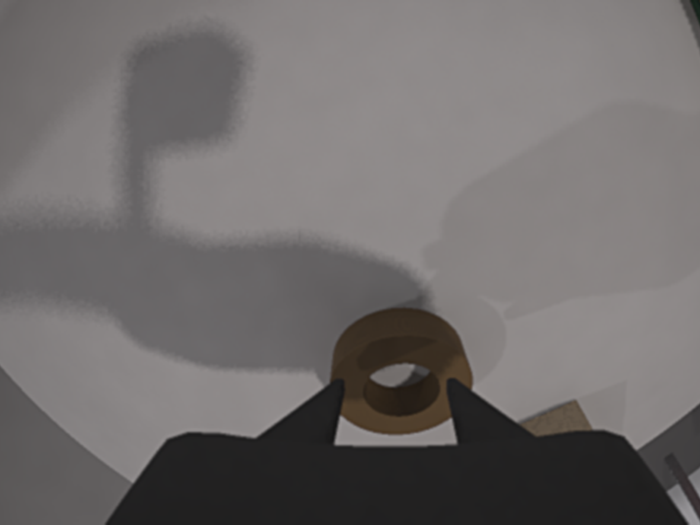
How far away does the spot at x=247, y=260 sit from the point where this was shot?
5.4 inches.

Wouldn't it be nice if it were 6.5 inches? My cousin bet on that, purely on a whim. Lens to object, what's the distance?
5.4 inches.

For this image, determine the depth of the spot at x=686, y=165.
4.2 inches.

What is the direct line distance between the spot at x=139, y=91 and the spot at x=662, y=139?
8.3 inches.

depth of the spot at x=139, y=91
4.3 inches.

